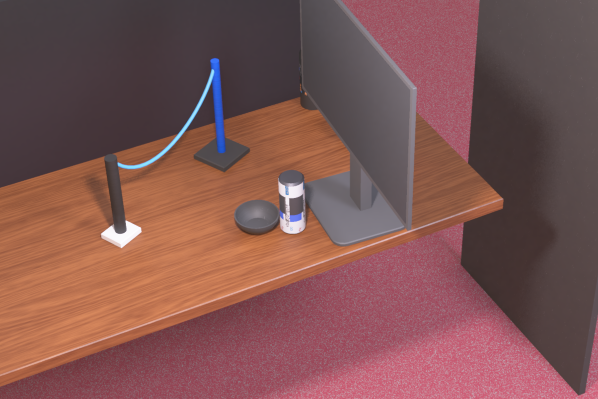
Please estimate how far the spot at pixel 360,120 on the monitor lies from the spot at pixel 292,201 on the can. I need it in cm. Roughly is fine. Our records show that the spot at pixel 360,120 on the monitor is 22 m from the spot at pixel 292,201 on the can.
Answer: 22 m can't be right. It looks like about 22cm.
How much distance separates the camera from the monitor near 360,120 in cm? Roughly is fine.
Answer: About 260cm.
